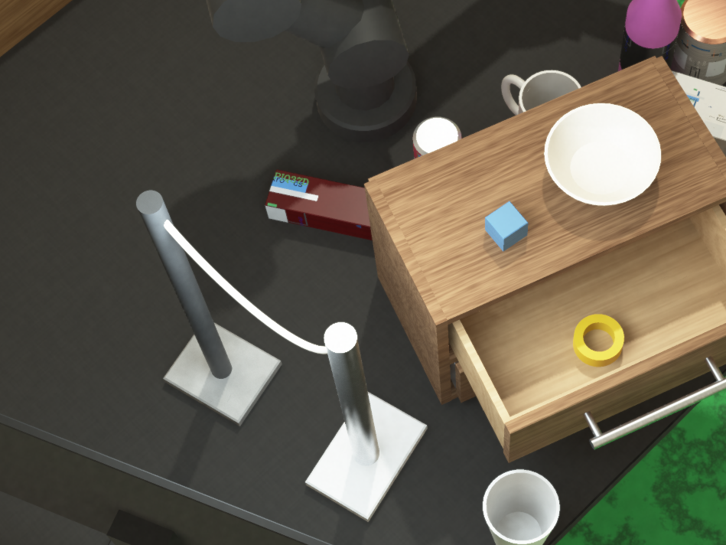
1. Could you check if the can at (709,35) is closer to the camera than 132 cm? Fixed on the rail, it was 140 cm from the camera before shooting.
no
